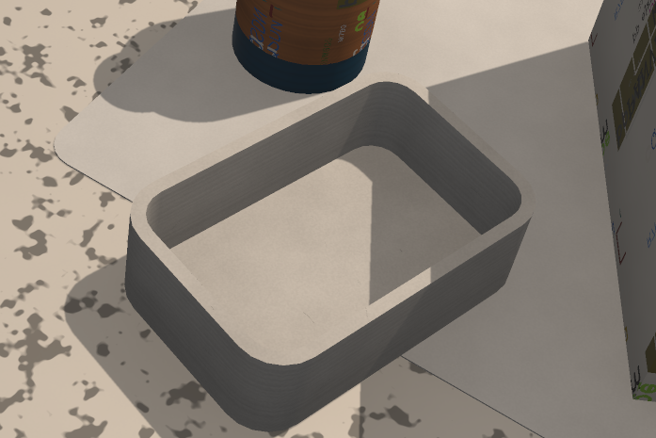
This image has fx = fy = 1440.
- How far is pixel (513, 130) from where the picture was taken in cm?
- 53.3 centimetres.
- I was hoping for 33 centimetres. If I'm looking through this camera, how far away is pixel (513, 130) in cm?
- 53.3 centimetres.
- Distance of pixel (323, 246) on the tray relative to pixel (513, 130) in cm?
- 9.8 centimetres.
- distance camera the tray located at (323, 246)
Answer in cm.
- 47.9 centimetres.
